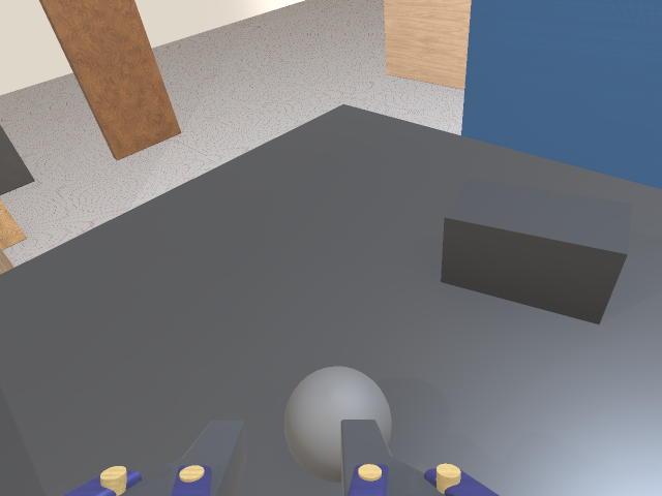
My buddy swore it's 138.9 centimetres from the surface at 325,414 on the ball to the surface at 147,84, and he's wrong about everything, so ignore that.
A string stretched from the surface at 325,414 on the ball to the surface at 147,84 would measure 254.7 centimetres.
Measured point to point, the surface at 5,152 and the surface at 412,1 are 228.5 centimetres apart.
